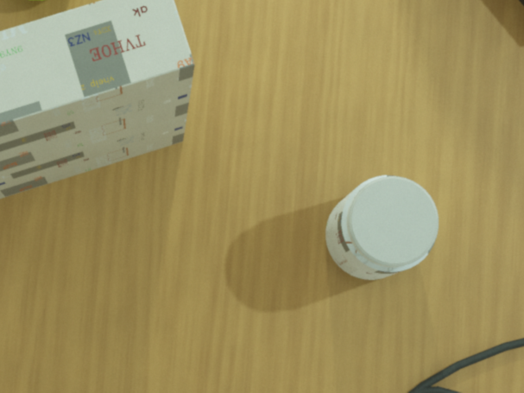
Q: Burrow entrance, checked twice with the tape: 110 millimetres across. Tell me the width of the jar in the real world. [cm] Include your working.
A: Distance: about 109.4 cm
Opposite edges: (353, 190), (411, 267)
Size in pixels = sqrt((411 - 353)^2 + (267 - 190)^2) = 96 px
Focal length: about 1540 px
Actual size = distance * size in pixels / focal length = 109.4 * 96 / 1540 = 6.8 cm
